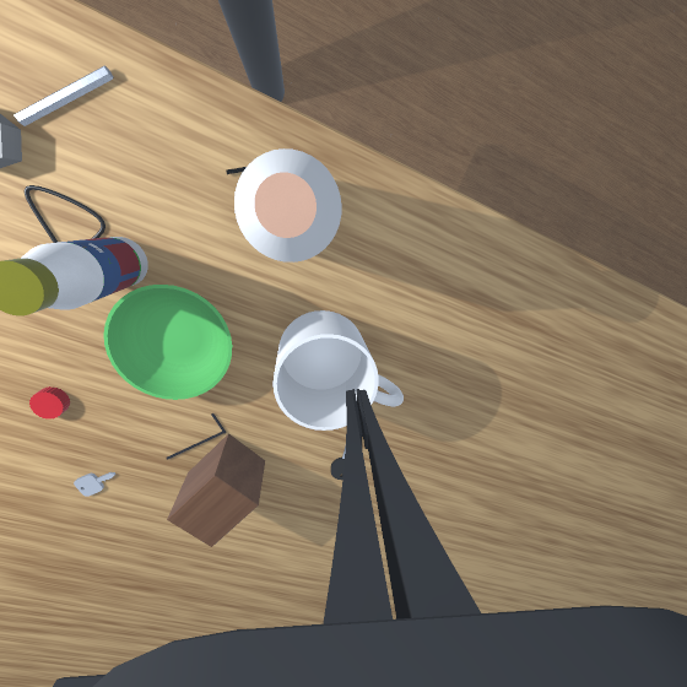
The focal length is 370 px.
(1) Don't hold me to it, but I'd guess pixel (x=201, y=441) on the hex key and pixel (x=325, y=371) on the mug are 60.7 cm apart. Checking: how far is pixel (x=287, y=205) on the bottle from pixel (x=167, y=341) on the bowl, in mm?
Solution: 222 millimetres
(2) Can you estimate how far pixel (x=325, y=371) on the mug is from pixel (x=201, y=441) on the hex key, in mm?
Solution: 149 millimetres
